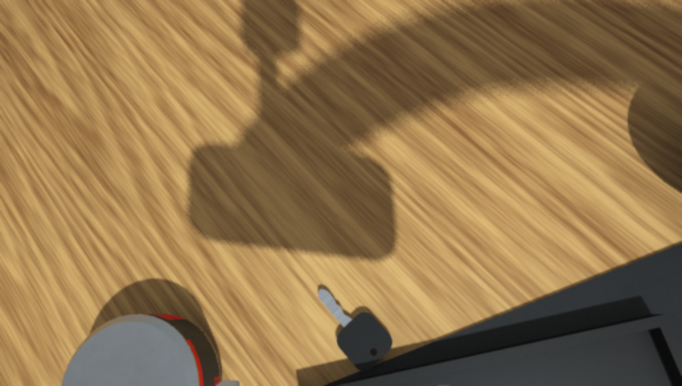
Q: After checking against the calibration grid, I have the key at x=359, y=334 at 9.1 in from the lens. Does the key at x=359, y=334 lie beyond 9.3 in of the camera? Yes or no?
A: No
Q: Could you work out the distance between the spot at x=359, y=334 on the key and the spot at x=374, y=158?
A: 4.2 in
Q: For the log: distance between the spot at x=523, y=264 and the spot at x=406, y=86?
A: 5.2 in
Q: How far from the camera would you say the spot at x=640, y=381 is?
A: 8 in
